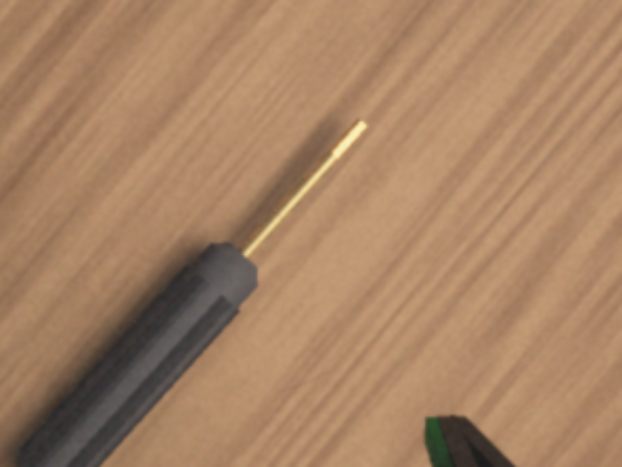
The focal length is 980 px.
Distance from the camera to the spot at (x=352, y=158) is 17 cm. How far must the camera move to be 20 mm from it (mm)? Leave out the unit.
150
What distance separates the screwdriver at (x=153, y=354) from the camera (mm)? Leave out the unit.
154
